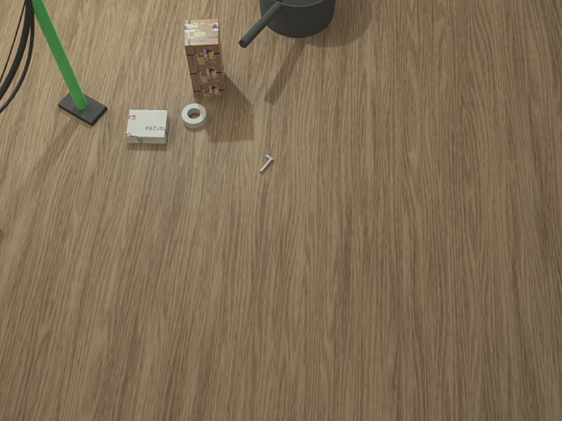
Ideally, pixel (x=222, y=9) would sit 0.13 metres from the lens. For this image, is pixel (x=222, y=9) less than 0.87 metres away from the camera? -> No
